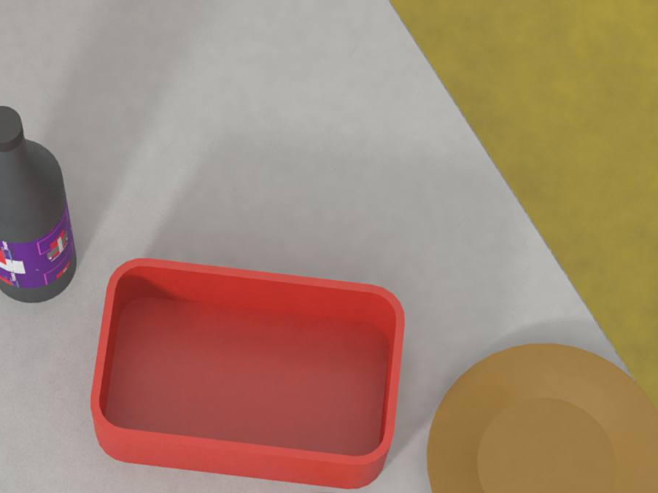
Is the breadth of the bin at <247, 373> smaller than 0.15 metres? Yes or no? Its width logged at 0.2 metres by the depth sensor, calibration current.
no

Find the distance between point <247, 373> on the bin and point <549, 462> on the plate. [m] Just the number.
0.31

